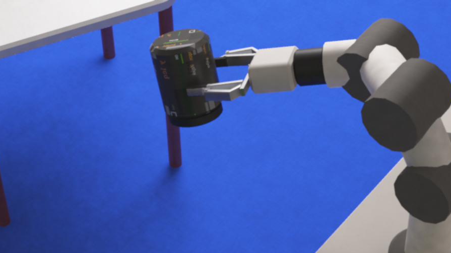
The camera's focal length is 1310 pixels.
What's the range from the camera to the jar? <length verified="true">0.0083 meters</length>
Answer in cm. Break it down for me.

0.0083 meters can't be right, so I'll go by the picture.
Real size ≈ 13.8 cm
Edges: (176, 30), (199, 125)
Size in pixels = √((199 - 176)² + (125 - 30)²) = 98 px
Distance from the camera = focal length · real size / size in pixels = 1310 · 13.8 / 98 = 184.5 cm
